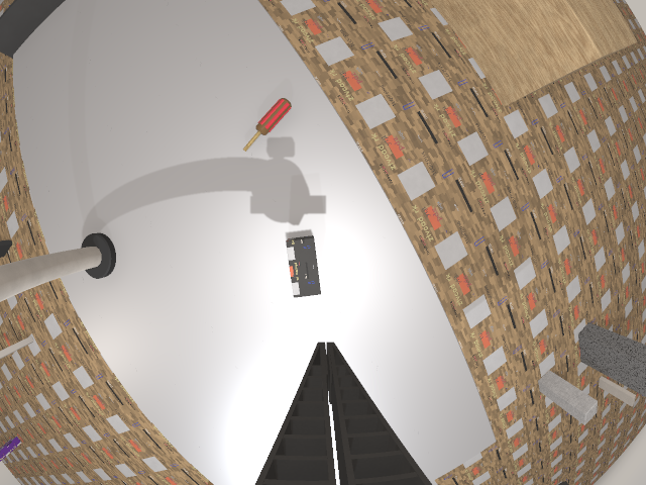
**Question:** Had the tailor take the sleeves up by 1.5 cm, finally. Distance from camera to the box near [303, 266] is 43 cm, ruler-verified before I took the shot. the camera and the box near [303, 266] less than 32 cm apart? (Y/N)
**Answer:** N

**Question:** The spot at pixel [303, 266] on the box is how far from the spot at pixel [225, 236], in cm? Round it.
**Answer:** about 15 cm

